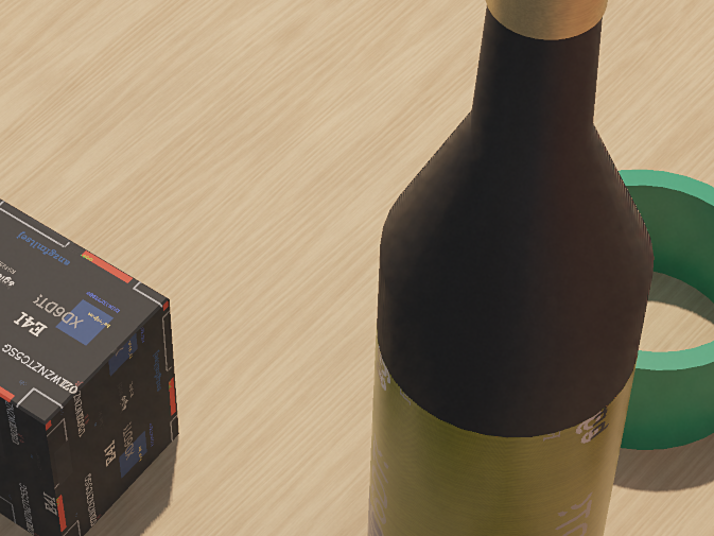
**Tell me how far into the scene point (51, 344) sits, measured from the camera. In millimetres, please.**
748 mm.

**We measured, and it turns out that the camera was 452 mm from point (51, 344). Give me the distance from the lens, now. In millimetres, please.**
452 mm.

